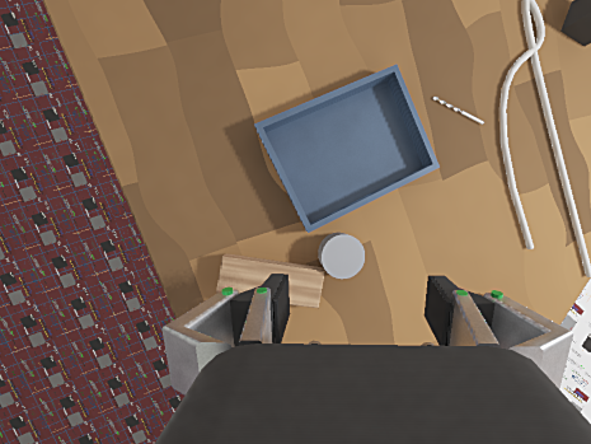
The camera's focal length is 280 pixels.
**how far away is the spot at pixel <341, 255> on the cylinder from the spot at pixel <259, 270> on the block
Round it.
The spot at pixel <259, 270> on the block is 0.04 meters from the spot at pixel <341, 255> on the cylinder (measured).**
0.04 meters

